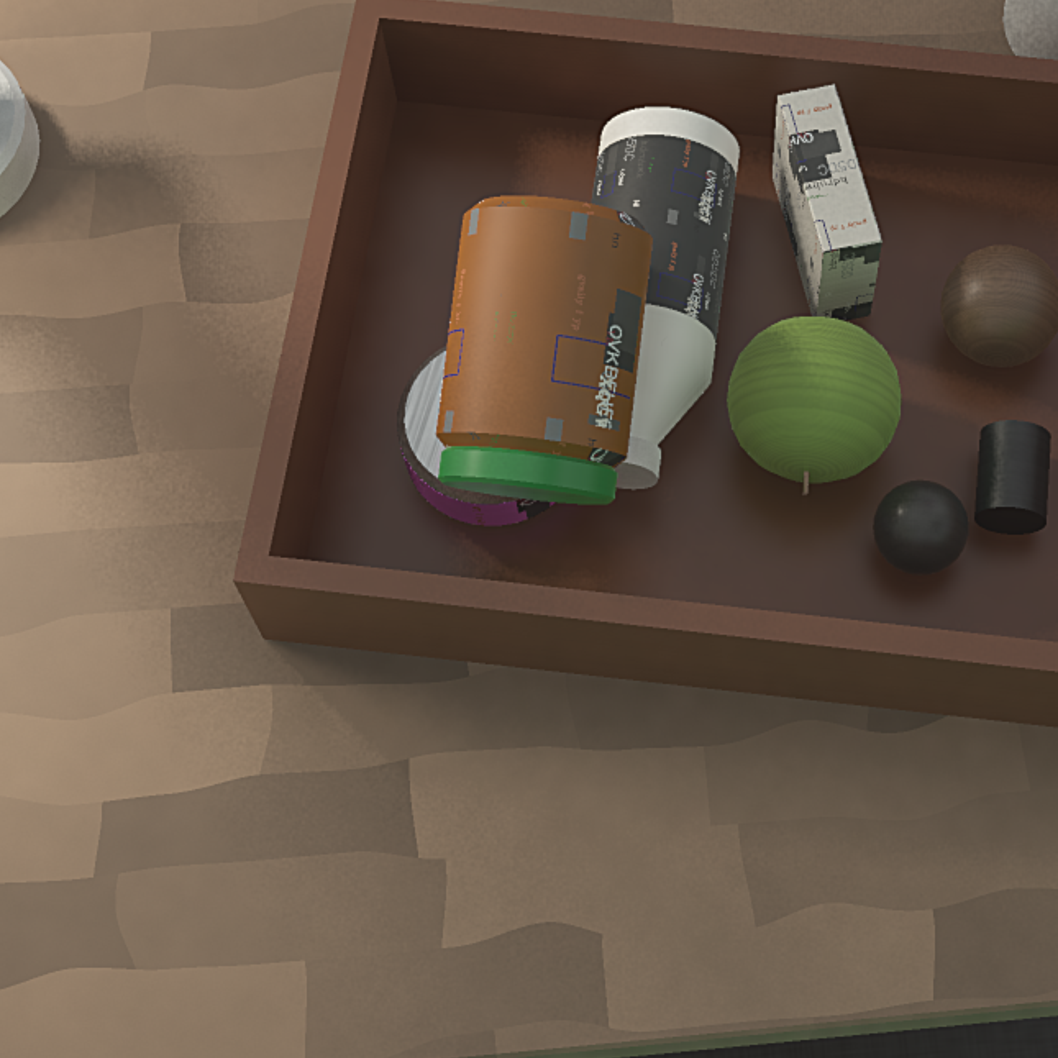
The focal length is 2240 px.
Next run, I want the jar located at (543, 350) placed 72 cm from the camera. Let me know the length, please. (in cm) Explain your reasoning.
Distance from the camera: about 92.4 cm
Endpoints: (525, 497), (560, 199)
Size in the image = sqrt((560 - 525)^2 + (497 - 199)^2) = 300 px
Physical size = distance from the camera * size in the image / focal length = 92.4 * 300 / 2240 = 12.4 cm
